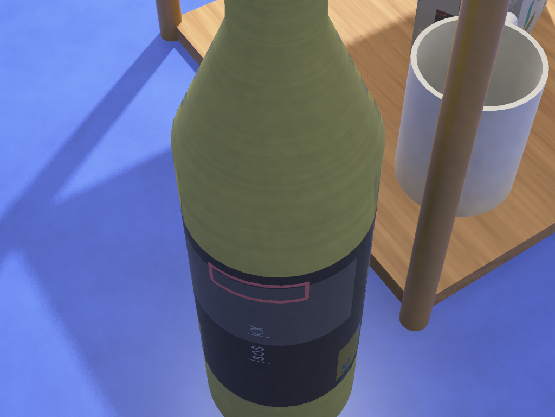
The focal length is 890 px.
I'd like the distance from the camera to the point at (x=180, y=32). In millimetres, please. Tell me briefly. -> Along the camera's viewing axis, the point at (x=180, y=32) is 605 mm out.
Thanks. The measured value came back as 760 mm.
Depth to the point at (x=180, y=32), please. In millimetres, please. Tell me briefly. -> The point at (x=180, y=32) has a depth from the camera of 760 mm.
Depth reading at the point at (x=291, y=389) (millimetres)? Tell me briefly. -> Measured from the camera, the point at (x=291, y=389) is 499 mm away.
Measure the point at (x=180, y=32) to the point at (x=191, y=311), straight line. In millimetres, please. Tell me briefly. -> Measured point to point, the point at (x=180, y=32) and the point at (x=191, y=311) are 266 mm apart.
